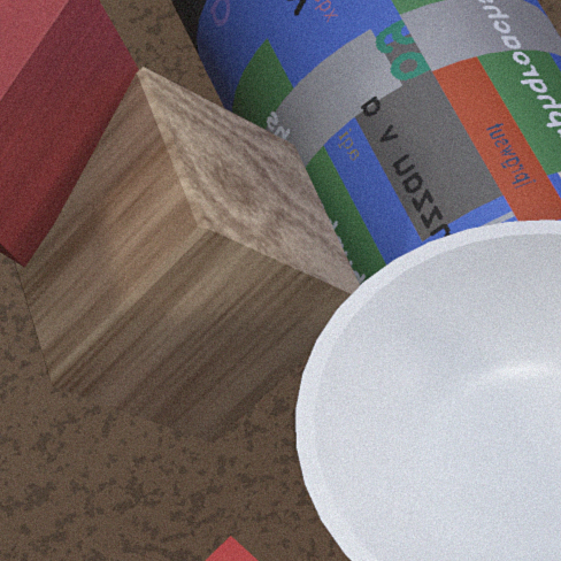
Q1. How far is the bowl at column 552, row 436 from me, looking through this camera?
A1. 33 cm.

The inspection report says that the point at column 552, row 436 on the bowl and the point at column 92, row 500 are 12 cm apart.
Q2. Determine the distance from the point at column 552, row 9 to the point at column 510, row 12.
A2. 7.9 cm.

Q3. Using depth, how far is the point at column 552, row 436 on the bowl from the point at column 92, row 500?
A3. 12 cm.

